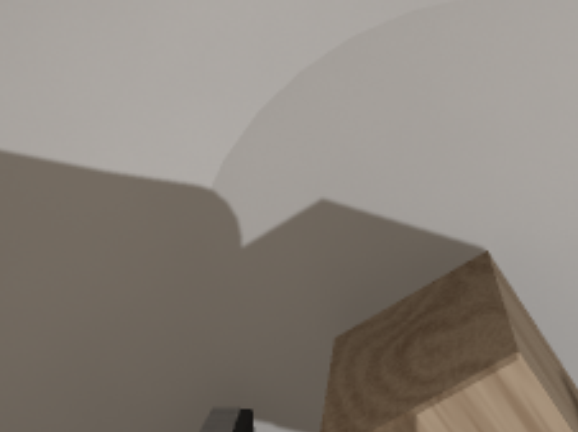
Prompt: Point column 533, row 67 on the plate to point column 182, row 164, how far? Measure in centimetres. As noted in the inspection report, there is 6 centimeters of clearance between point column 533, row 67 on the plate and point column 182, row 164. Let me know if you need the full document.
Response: 6 centimetres

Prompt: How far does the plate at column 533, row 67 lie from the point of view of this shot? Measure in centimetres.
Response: 10.4 centimetres

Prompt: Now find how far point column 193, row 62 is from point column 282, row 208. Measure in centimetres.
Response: 2.9 centimetres

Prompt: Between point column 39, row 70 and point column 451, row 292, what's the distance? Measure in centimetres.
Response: 7.3 centimetres

